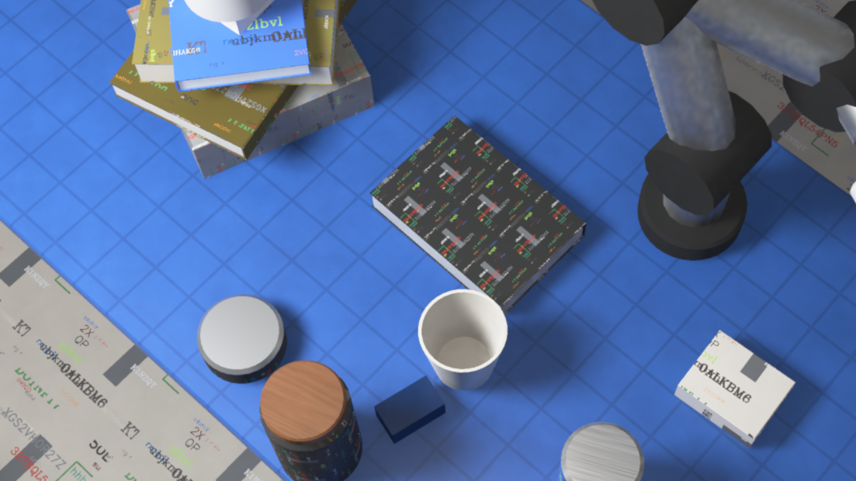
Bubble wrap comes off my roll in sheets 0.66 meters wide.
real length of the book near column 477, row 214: 0.19 meters.
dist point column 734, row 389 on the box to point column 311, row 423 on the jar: 0.42 meters.
